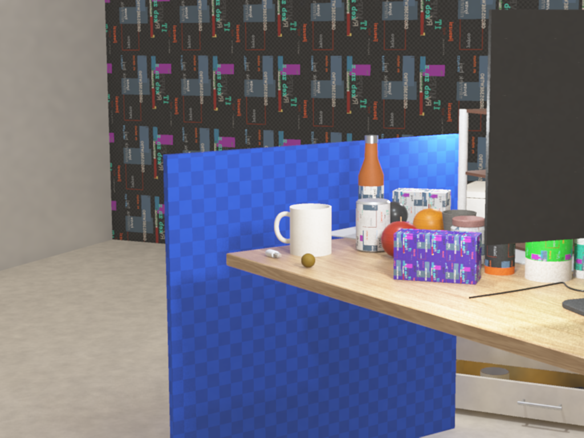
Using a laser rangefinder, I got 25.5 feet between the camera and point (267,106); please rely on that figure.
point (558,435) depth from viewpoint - 14 feet
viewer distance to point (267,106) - 25.5 feet
